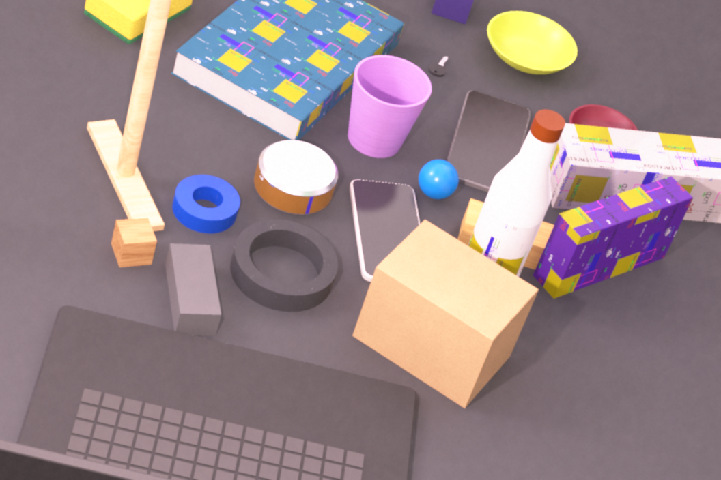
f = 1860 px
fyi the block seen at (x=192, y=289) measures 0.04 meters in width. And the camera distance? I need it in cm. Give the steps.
Physical size = 4.0 cm (your figure)
Endpoints: (169, 292), (216, 286)
Apparent size = sqrt((216 - 169)**2 + (292 - 286)**2) = 47 px
Distance from the camera = focal length * physical size / apparent size = 1860 * 4.0 / 47 = 158.3 cm
